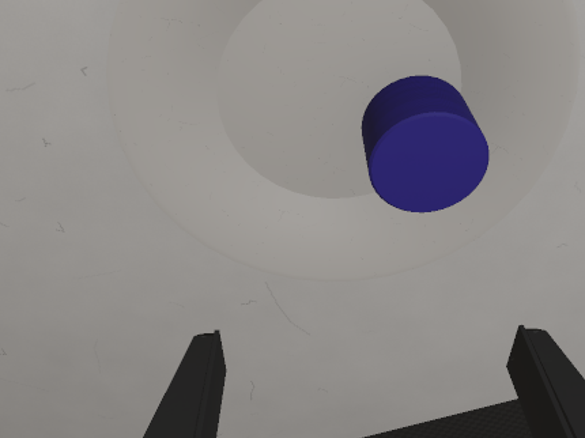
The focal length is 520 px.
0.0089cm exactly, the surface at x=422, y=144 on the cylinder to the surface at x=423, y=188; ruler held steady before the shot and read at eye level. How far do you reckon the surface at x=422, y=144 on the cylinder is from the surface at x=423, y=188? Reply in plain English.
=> That 0.0089cm doesn't fit this picture. I'd estimate 1.8cm.
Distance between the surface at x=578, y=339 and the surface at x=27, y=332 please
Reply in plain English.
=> Estimated: 31.1cm.
